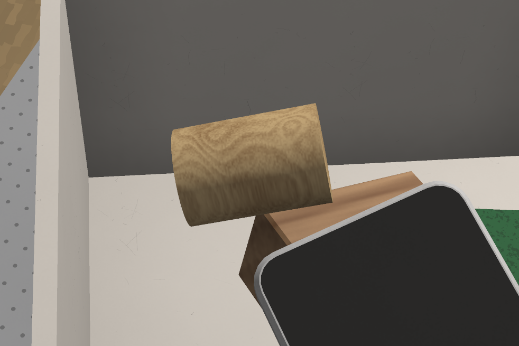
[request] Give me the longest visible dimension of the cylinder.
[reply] 1.8 inches
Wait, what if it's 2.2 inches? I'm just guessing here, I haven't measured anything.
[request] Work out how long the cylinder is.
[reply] 1.8 inches
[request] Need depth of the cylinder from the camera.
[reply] 12.1 inches
